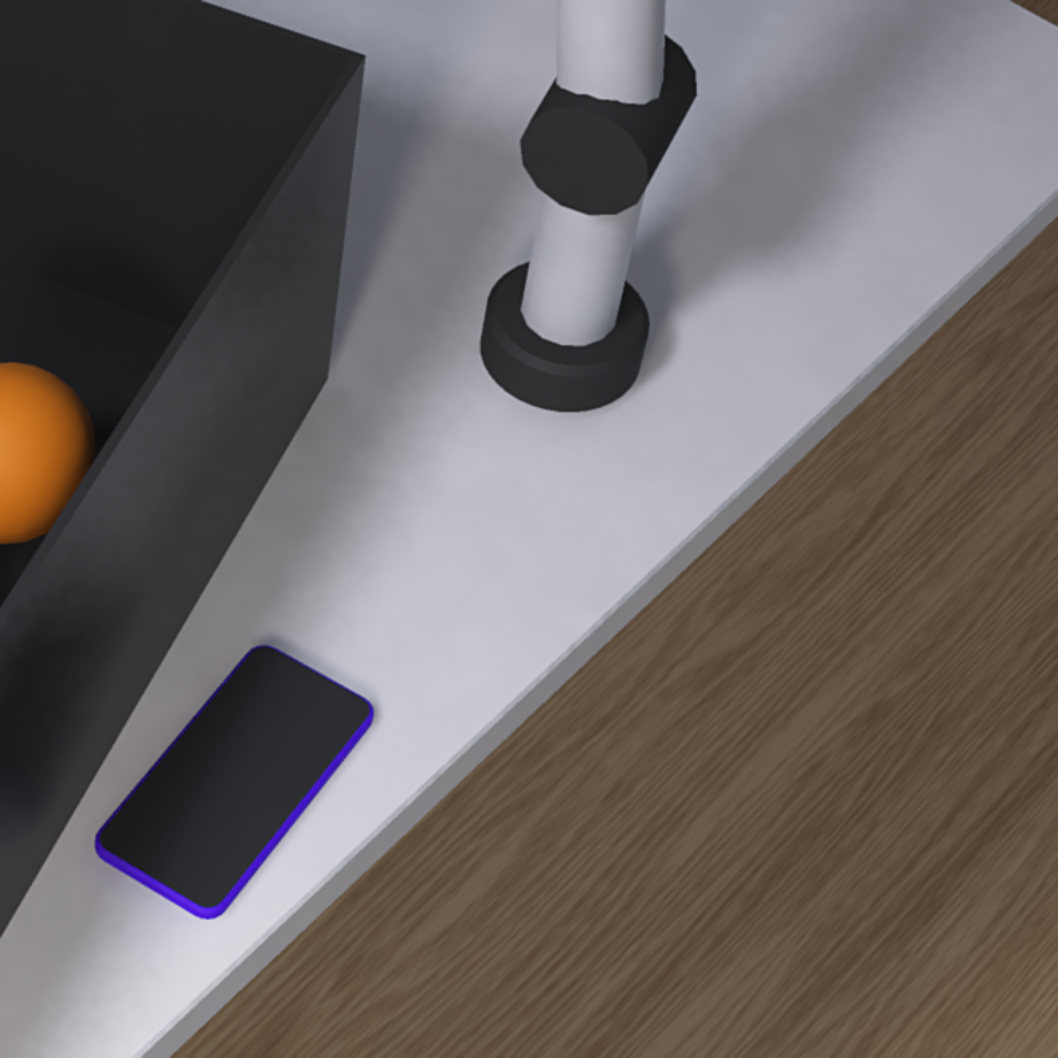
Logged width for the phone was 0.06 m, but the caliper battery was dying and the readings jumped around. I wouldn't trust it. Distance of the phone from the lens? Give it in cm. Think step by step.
Actual span ≈ 6.8 cm
Edge pixels: (179, 736), (292, 825)
Span in the image = √((292 - 179)² + (825 - 736)²) = 144 px
Focal length ≈ 2870 px
Distance = focal length · actual span / span in the image = 2870 · 6.8 / 144 = 135.5 cm
